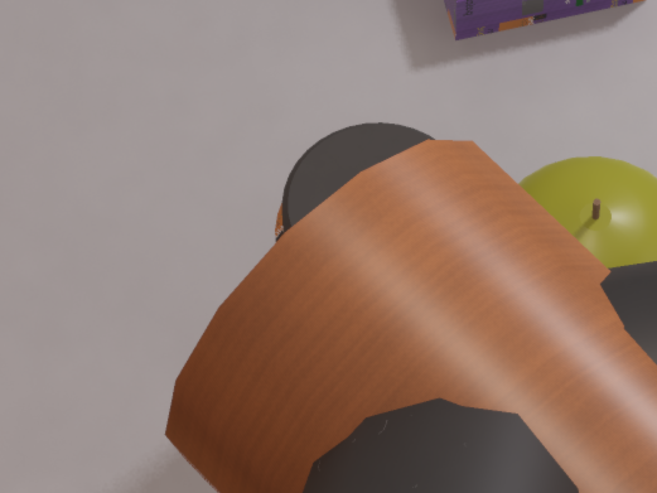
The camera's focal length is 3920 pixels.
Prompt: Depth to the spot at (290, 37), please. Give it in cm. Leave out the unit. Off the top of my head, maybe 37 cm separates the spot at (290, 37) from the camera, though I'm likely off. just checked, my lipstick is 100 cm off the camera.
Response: 142.5

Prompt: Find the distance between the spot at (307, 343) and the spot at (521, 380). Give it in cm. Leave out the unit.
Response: 5.3

